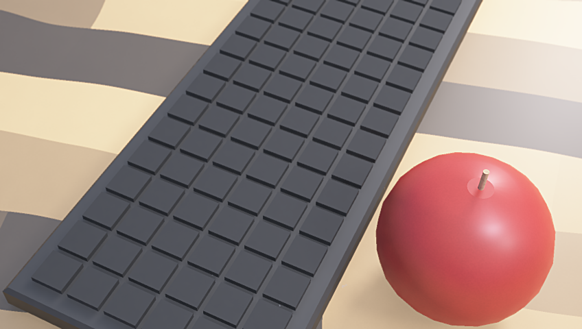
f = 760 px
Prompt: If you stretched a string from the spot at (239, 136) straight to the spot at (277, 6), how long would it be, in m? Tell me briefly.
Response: Looks like 0.11 m.

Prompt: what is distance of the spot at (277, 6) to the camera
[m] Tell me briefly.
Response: It's about 0.465 m away.

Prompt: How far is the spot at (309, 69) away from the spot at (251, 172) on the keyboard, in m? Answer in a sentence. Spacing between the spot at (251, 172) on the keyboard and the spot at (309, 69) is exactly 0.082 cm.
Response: Roughly 0.082 m. The 0.082 cm figure must have the wrong number or unit.

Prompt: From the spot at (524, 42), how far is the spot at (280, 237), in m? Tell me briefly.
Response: It's about 0.223 m.

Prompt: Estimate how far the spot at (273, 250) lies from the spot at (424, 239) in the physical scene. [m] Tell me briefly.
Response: Approximately 0.076 m.

